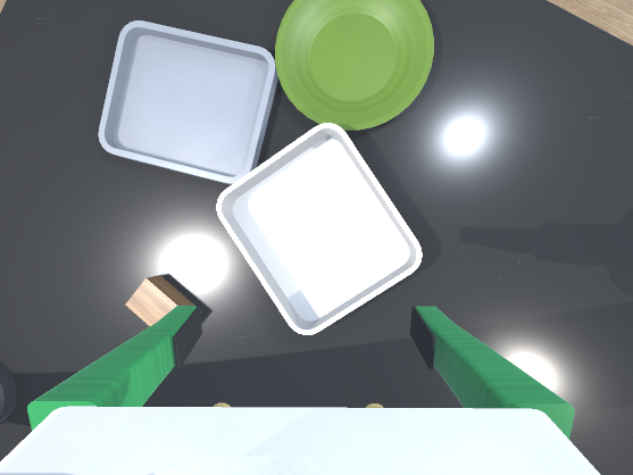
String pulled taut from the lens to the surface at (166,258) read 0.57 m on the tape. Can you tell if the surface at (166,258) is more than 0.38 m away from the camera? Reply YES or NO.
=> YES.
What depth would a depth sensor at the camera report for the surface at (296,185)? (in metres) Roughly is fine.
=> The depth is 0.55 m.
